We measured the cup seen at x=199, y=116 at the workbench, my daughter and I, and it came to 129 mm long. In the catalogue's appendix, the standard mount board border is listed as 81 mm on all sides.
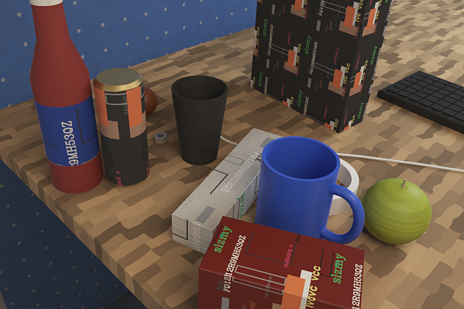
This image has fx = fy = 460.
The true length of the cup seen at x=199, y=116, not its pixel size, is 129 mm.
